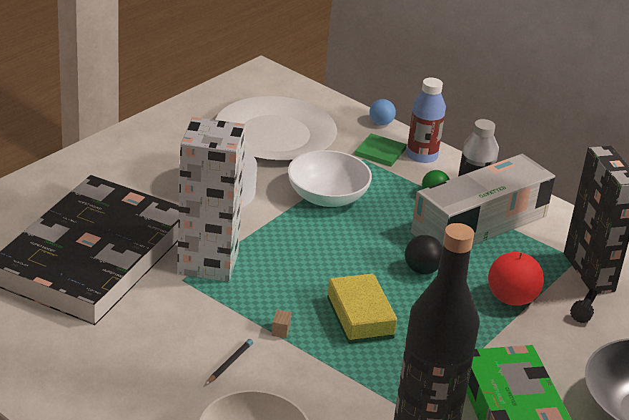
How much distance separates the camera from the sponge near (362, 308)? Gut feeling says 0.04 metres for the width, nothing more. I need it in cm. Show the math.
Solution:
Actual size: about 7.0 cm
Edge pixels: (337, 319), (385, 297)
Size in pixels = sqrt((385 - 337)^2 + (319 - 297)^2) = 53 px
Focal length: about 1290 px
Distance = focal length * actual size / size in pixels = 1290 * 7.0 / 53 = 170.4 cm
